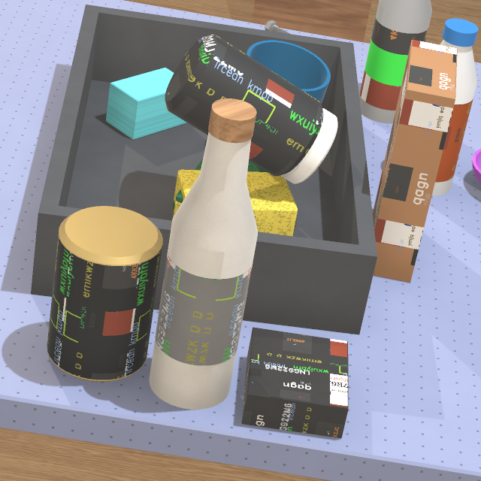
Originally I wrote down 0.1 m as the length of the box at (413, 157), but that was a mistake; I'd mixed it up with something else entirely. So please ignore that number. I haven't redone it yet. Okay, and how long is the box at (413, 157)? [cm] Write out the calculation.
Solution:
Depth ≈ 132.1 cm
Endpoints: (386, 277), (438, 45)
Apparent span = sqrt((438 - 386)^2 + (277 - 45)^2) = 238 px
Focal length ≈ 1580 px
Physical span = depth * apparent span / focal length = 132.1 * 238 / 1580 = 19.9 cm
